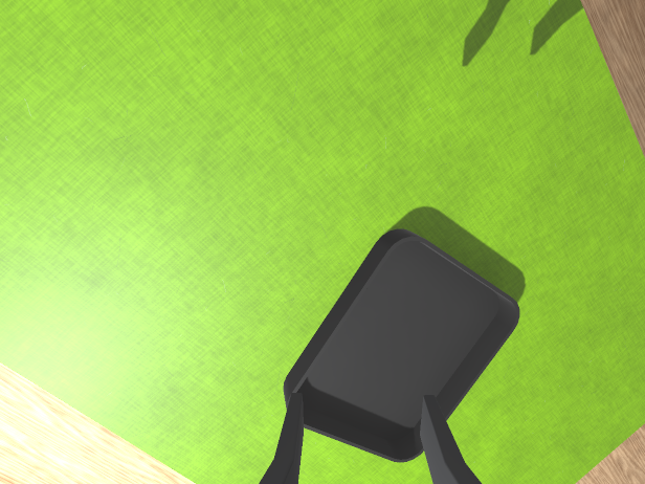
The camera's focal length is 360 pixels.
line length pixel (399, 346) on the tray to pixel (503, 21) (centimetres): 35
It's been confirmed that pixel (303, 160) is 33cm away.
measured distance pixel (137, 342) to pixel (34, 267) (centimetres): 11
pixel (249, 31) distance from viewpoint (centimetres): 29
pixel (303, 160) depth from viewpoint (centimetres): 33
